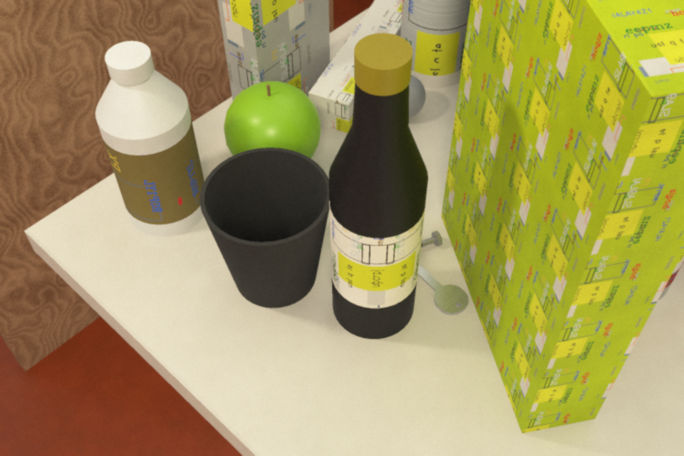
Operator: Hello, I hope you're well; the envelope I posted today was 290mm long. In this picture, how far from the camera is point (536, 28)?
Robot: around 390mm
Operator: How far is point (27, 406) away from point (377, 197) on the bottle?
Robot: around 1001mm
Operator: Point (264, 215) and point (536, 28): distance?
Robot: around 273mm
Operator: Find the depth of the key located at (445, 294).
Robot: around 586mm
